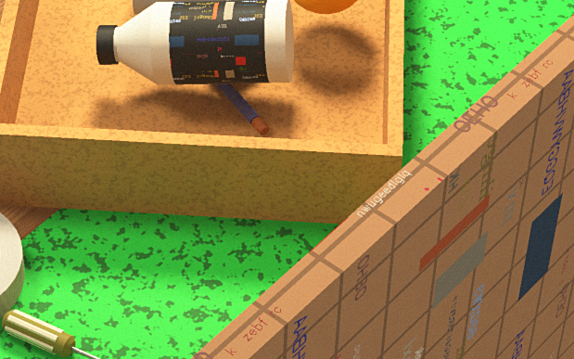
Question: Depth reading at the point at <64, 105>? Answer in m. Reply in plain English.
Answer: 1.51 m from the camera.

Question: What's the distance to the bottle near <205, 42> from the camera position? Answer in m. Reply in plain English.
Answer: The depth is 1.45 m.

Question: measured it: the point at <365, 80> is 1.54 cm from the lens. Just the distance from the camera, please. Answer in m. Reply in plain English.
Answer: That 1.54 cm doesn't fit this picture. I'd estimate 1.54 m.

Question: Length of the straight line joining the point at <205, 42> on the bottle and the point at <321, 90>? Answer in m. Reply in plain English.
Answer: roughly 0.12 m

